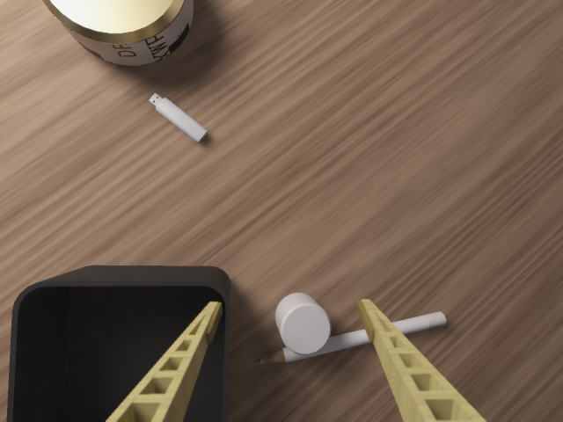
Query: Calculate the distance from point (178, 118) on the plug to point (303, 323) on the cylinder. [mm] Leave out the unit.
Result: 159
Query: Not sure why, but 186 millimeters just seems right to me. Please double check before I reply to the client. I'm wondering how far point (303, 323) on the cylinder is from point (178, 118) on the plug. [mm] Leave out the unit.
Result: 159
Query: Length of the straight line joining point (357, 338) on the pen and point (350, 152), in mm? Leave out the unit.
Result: 136
